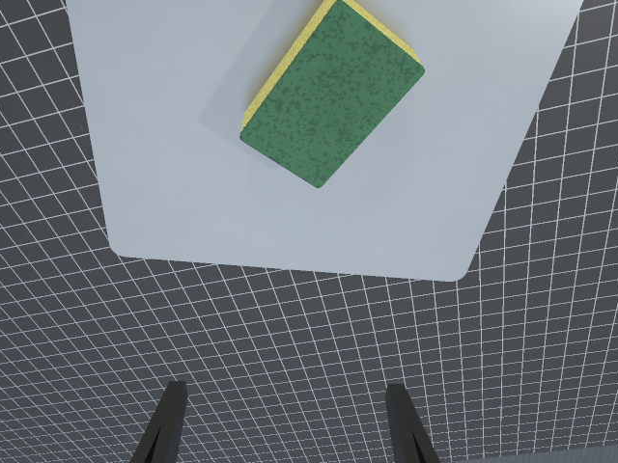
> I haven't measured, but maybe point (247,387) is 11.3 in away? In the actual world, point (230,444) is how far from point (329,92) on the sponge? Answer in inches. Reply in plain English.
A string stretched from point (329,92) on the sponge to point (230,444) would measure 21 in.
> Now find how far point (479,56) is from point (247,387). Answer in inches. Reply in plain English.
From point (247,387) to point (479,56) it is 17.2 in.
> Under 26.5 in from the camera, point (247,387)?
yes
